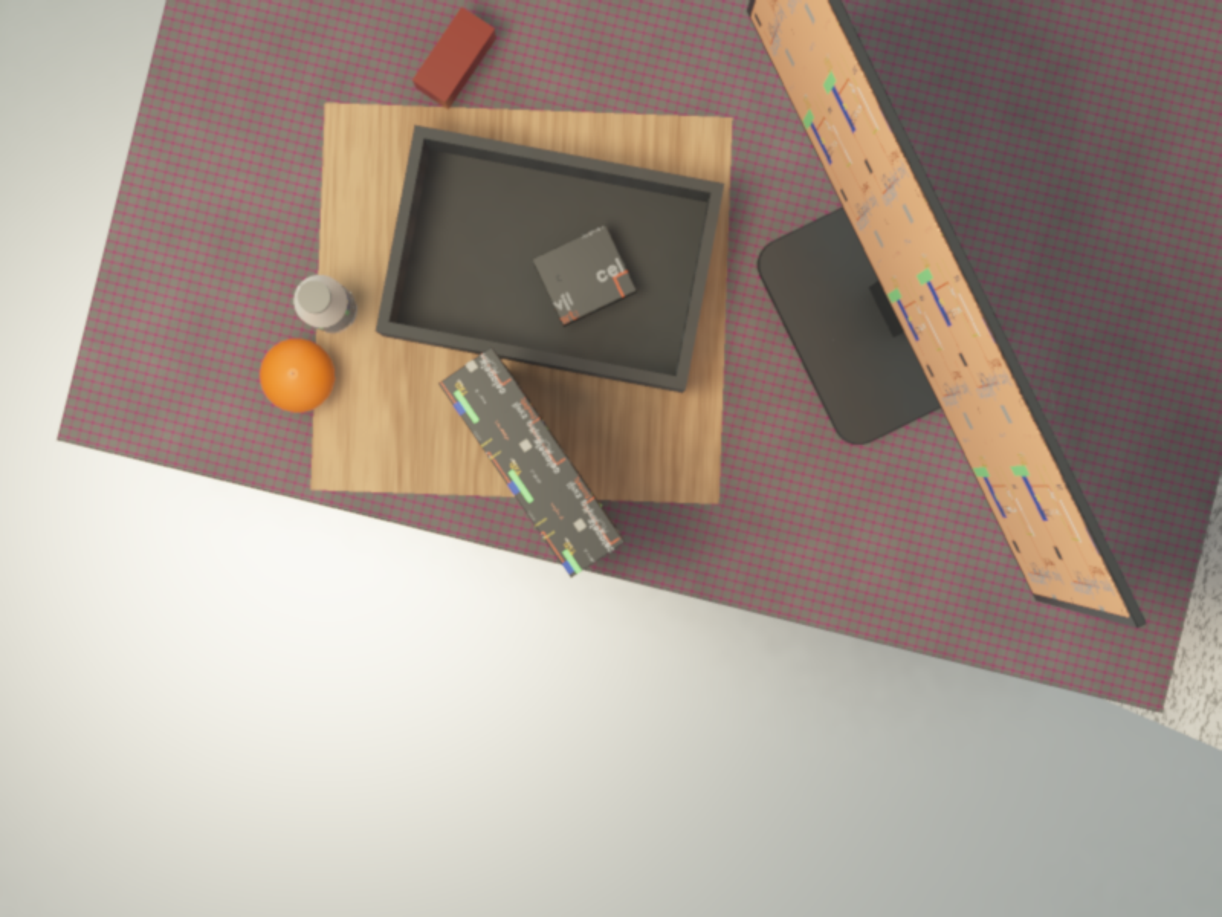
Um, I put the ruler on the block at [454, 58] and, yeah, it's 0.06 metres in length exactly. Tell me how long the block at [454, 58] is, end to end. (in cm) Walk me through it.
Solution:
Physical span ≈ 6.0 cm (as stated)
No estimate is needed, so the answer is 6.0 cm.
